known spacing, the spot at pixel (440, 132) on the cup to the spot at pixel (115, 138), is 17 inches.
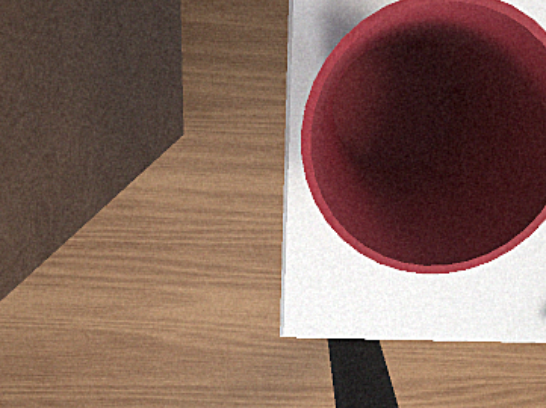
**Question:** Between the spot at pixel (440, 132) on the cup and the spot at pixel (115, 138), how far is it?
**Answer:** I get 17 inches.

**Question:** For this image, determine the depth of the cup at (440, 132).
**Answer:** It's 11.9 inches away.

